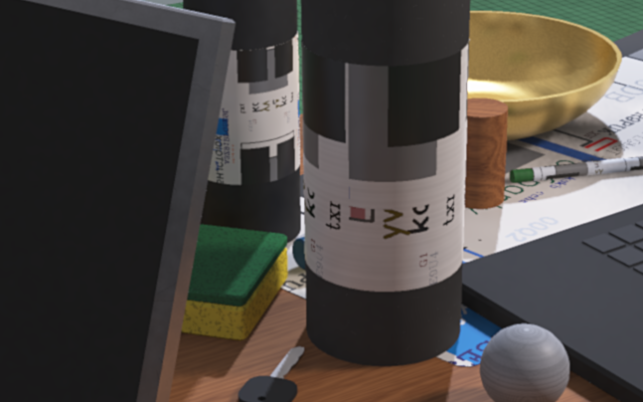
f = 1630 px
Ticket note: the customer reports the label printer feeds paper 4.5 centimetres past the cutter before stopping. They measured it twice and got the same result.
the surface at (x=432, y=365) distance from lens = 76.9 centimetres
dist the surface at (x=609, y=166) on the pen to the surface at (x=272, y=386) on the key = 31.1 centimetres
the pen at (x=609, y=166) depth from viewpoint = 96.7 centimetres
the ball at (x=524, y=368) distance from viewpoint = 70.7 centimetres
